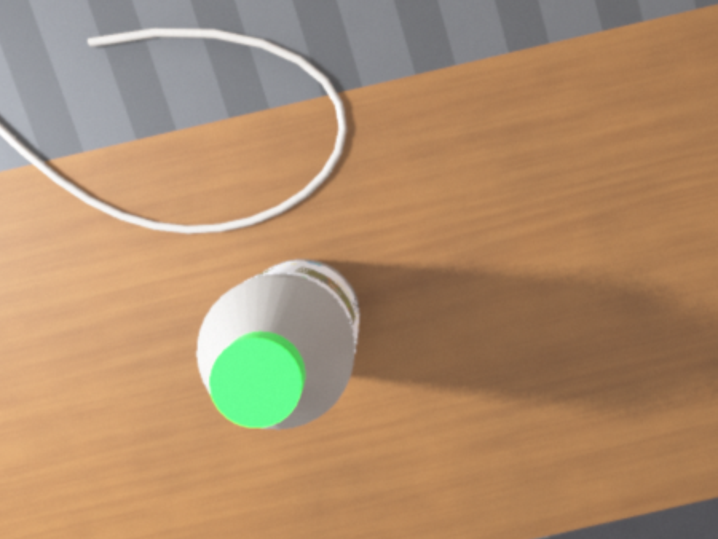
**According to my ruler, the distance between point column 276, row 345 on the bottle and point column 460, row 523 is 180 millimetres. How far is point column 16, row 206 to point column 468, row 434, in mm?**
229 millimetres

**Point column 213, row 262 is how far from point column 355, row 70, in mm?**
106 millimetres

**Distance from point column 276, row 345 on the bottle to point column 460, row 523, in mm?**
180 millimetres

